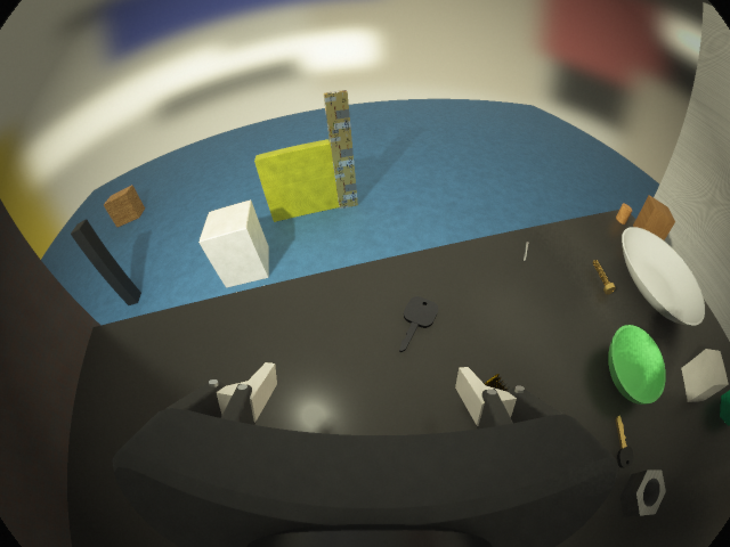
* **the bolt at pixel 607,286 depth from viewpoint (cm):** 21.9
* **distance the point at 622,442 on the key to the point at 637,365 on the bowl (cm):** 8.4
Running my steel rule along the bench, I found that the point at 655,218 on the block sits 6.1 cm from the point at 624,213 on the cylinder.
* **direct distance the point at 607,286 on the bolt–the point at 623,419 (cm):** 14.8
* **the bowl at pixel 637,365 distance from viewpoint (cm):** 16.2
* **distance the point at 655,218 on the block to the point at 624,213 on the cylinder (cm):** 6.1
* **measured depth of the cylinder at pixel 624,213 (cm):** 29.8
